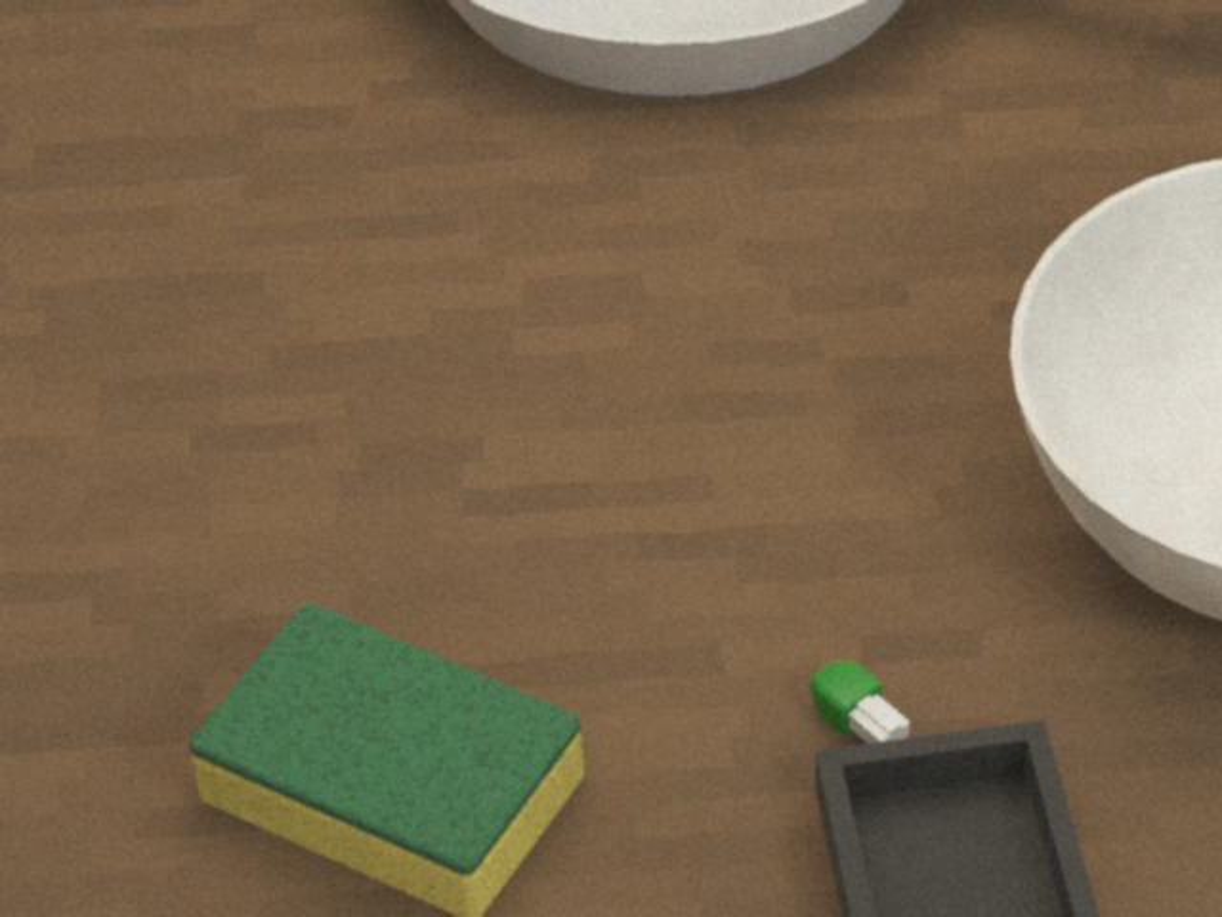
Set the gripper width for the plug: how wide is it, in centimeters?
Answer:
About 2 centimetres
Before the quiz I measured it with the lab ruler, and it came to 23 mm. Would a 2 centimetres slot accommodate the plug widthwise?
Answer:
No
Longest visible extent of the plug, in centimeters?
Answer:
About 3.8 centimetres
